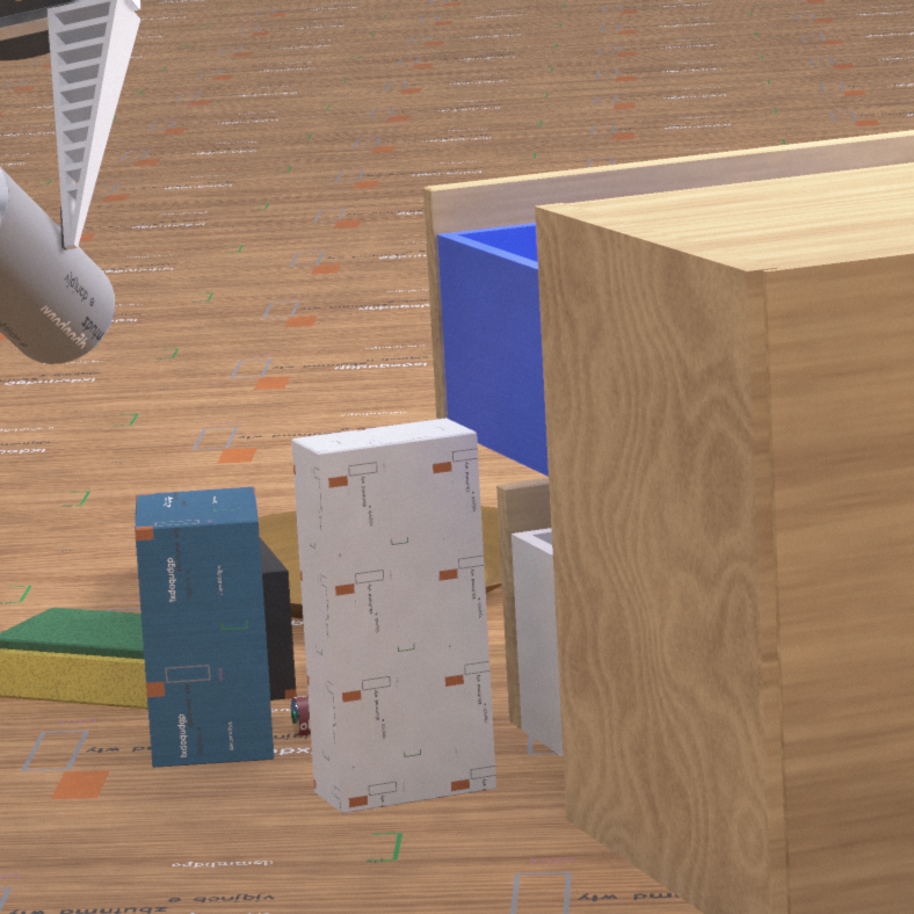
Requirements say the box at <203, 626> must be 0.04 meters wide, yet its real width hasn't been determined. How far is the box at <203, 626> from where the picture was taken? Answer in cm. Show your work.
True size ≈ 6.4 cm
Edge pixels: (142, 631), (265, 622)
Size in the image = √((265 - 142)² + (631 - 622)²) = 123 px
Focal length ≈ 3880 px
Distance = focal length · true size / size in the image = 3880 · 6.4 / 123 = 201.9 cm
